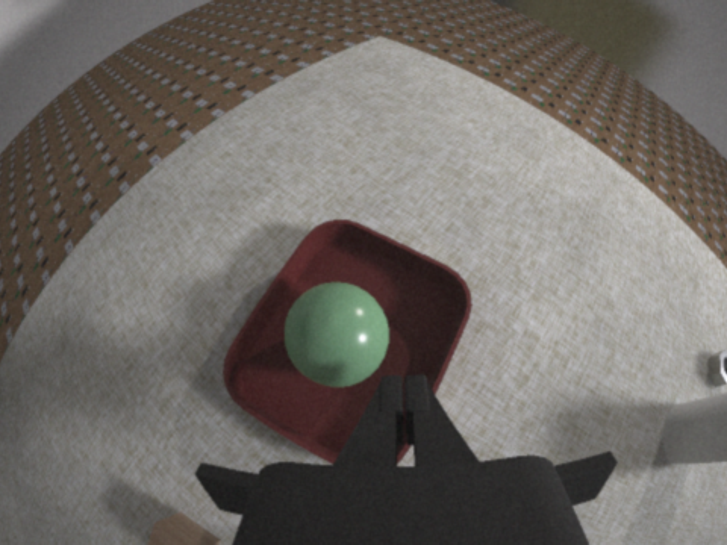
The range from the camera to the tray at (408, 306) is 20 cm.
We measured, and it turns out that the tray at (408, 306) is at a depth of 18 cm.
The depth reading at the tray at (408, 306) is 18 cm.
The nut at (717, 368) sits 14 cm from the camera.
